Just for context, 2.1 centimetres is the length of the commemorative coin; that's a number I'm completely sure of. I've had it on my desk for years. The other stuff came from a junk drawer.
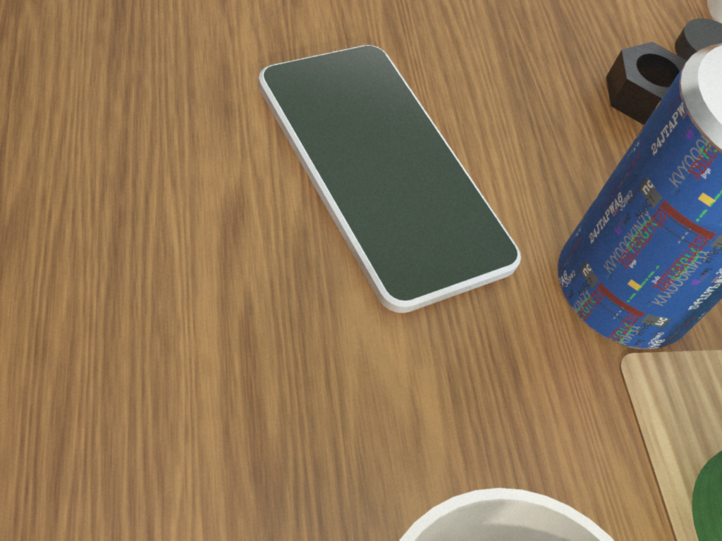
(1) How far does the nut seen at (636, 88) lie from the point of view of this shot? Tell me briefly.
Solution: The camera sees the nut seen at (636, 88) at a depth of 44.4 centimetres.
